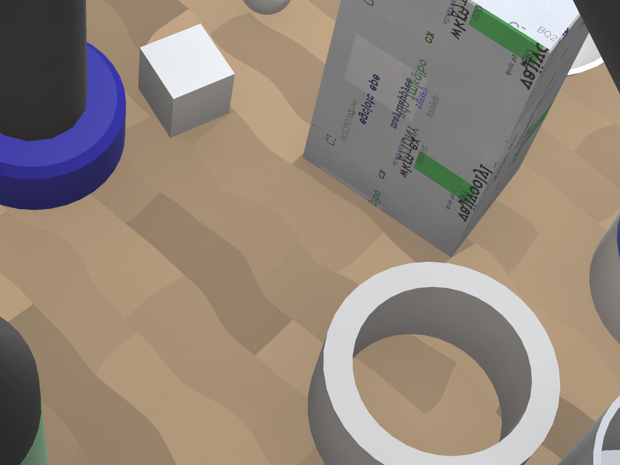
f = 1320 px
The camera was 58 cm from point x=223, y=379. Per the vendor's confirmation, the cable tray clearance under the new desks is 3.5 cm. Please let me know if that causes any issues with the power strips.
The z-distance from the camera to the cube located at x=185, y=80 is 61.5 cm.
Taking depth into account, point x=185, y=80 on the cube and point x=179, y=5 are 7.8 cm apart.
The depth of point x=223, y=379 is 58 cm.
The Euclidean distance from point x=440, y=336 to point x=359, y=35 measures 14.5 cm.
